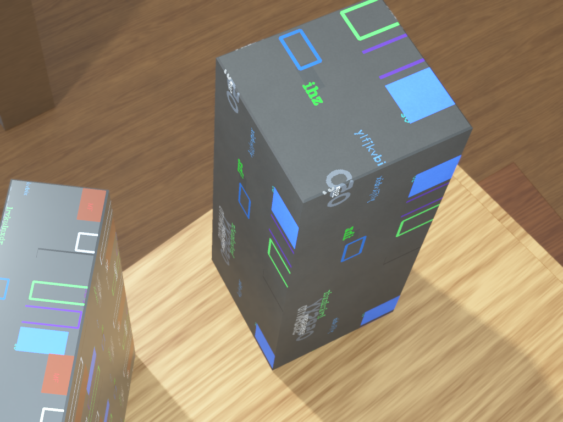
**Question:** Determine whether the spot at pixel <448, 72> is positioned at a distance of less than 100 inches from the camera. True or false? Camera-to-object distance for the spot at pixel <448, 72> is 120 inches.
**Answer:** false

